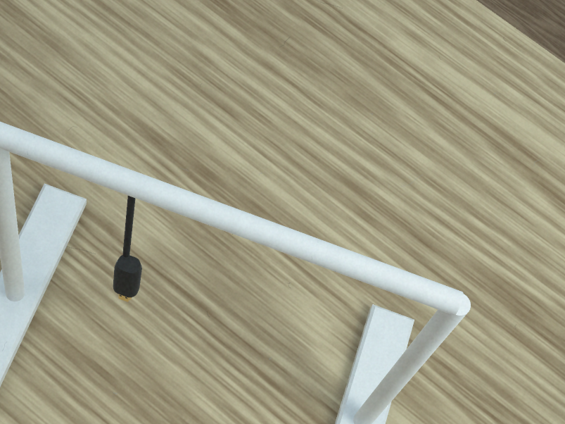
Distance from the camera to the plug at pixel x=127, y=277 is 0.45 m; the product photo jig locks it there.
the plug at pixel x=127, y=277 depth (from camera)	0.45 m
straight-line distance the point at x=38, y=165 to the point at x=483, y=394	0.26 m
